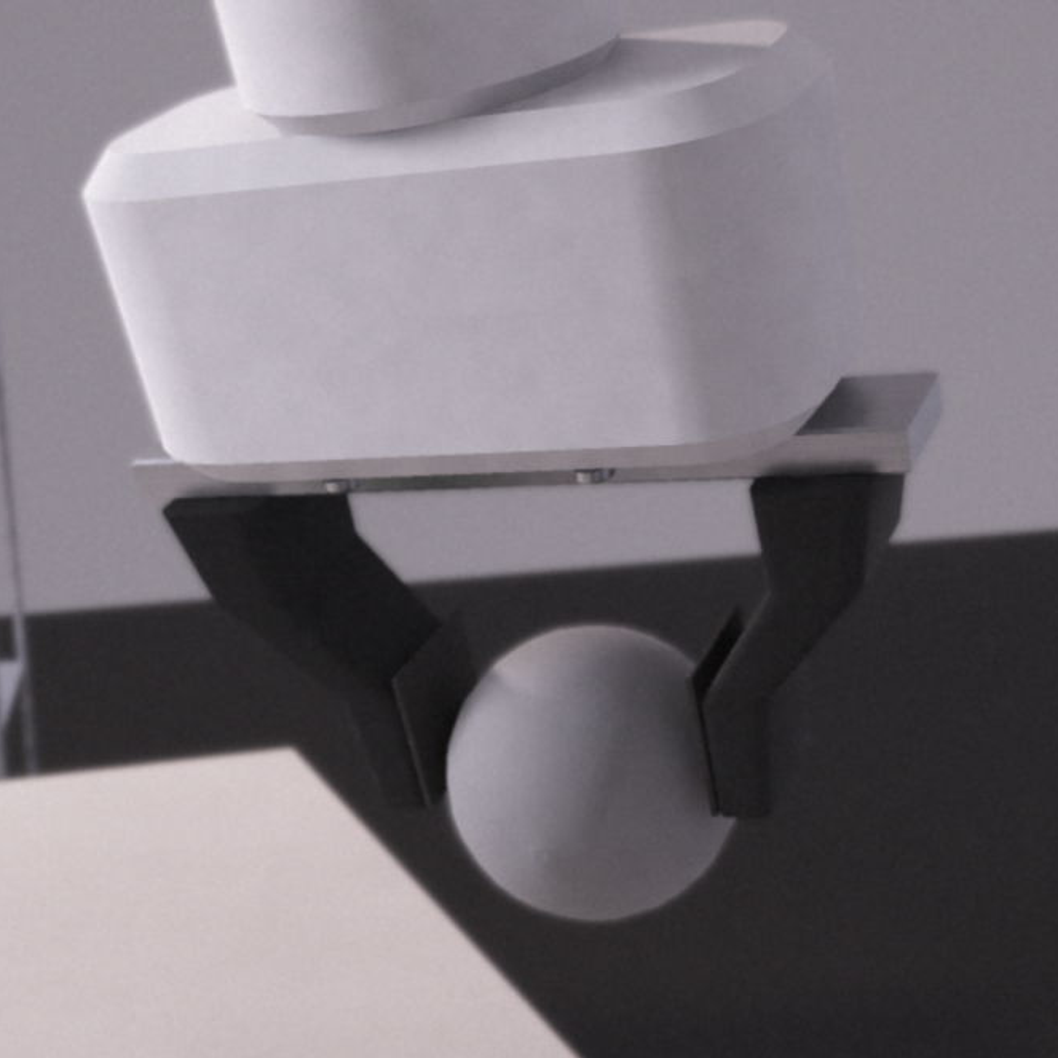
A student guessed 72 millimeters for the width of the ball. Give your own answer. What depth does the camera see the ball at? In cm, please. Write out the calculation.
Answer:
Real size ≈ 3.5 cm
Opposite edges: (452, 809), (696, 746)
Size in pixels = √((696 - 452)² + (809 - 746)²) = 252 px
Focal length ≈ 2020 px
Depth = focal length × real size / size in pixels = 2020 × 3.5 / 252 = 28.1 cm
